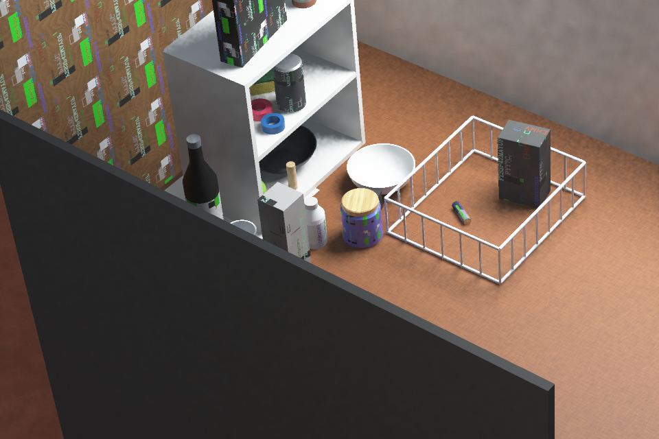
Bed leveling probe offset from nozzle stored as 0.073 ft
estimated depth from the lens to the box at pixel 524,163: 14 ft
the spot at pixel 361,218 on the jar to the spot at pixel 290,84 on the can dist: 1 ft
